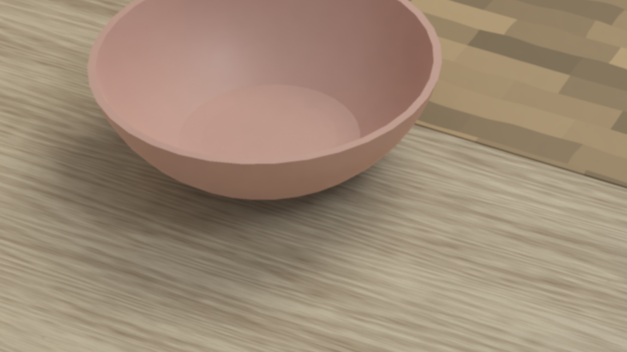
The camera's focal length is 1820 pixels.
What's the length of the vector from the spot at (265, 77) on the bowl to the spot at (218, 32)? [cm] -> 2.6
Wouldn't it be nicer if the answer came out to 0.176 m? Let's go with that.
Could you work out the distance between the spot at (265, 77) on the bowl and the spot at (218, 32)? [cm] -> 2.6
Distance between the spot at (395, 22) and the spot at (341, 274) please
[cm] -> 11.4
